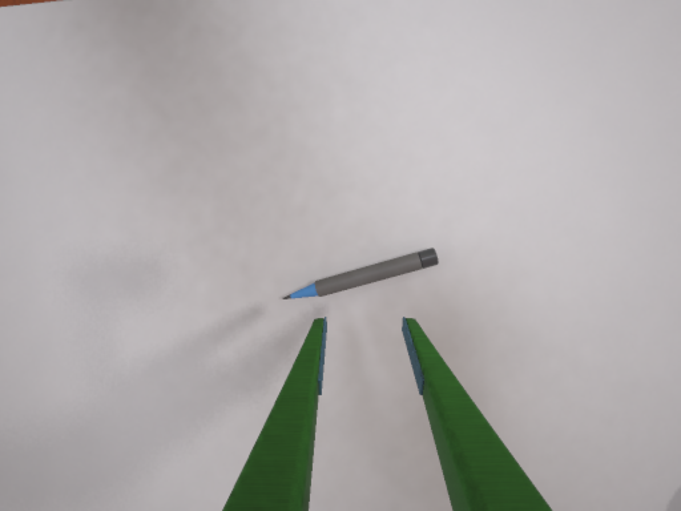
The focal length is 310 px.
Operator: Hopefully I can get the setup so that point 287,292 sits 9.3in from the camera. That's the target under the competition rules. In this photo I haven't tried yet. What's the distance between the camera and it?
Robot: 9.9in.
